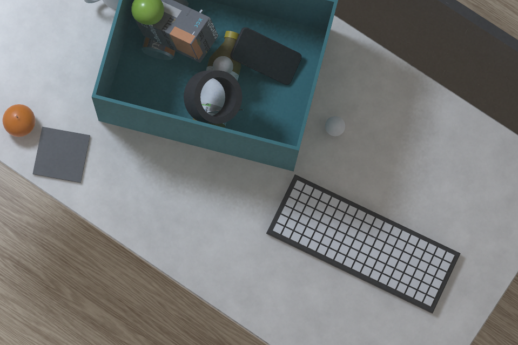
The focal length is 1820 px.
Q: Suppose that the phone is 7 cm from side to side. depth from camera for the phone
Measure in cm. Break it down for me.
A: Real size ≈ 7.0 cm, as given
Edges: (258, 71), (273, 40)
Size in the image = √((273 - 258)² + (71 - 40)²) = 34 px
Distance from the camera = focal length · real size / size in the image = 1820 · 7.0 / 34 = 374.7 cm
